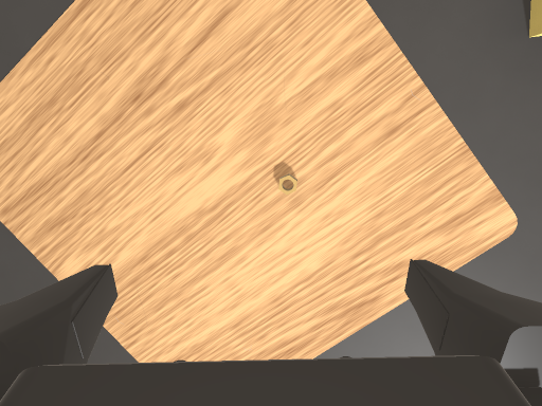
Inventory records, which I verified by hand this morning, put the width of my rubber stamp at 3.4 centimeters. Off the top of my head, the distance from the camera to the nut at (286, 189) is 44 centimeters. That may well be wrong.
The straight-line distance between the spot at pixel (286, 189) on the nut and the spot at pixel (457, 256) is 13.9 centimeters.
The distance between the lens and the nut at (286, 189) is 26.6 centimeters.
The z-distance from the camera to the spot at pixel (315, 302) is 29.2 centimeters.
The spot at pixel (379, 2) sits 23.5 centimeters from the camera.
